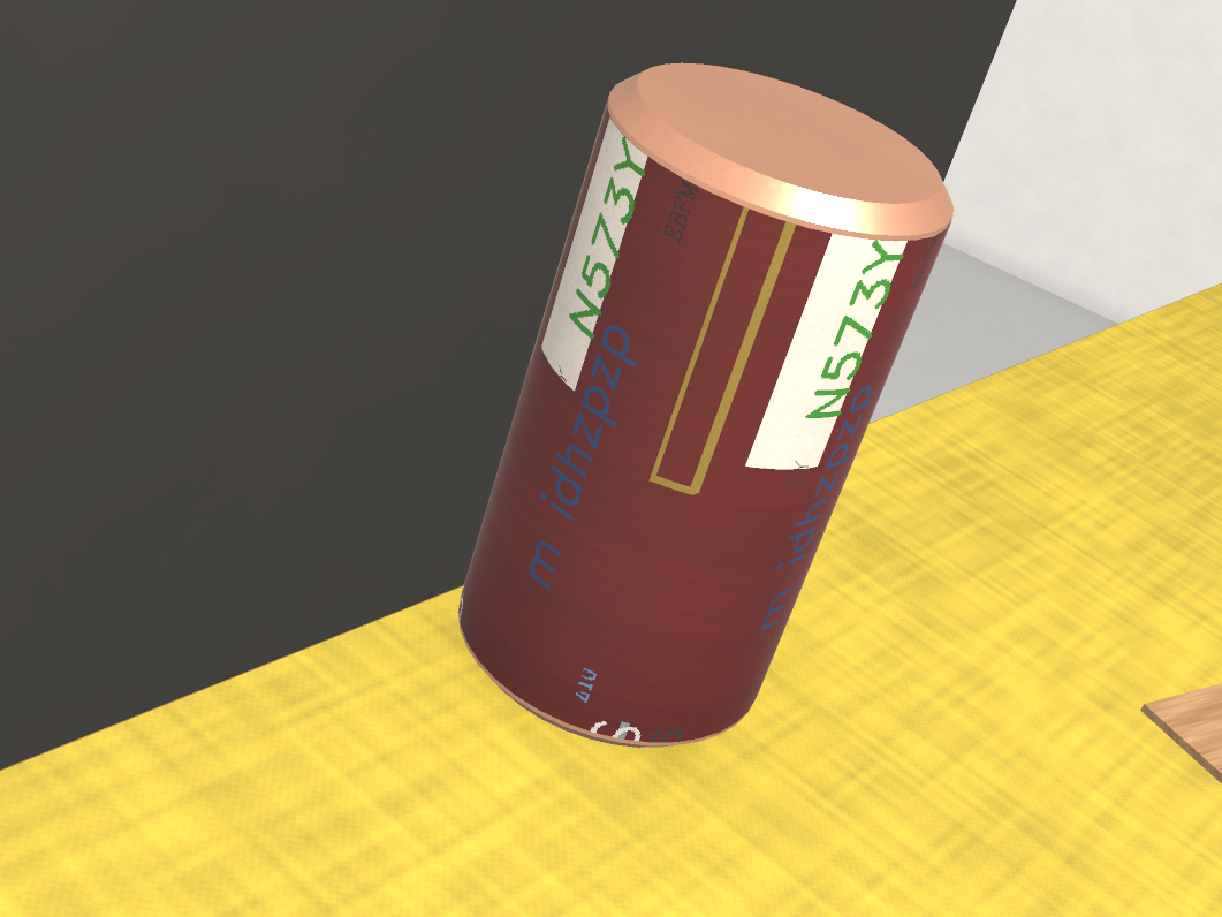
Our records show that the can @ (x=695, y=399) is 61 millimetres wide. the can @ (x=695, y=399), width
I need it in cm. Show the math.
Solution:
True size ≈ 6.1 cm, as given
There's nothing to calculate: the width is 6.1 cm.
